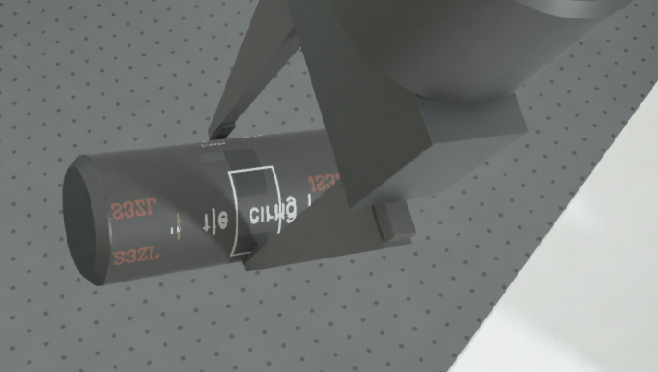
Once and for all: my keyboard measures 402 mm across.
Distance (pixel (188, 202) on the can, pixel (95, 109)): 1347 mm.
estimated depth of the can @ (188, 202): 405 mm.
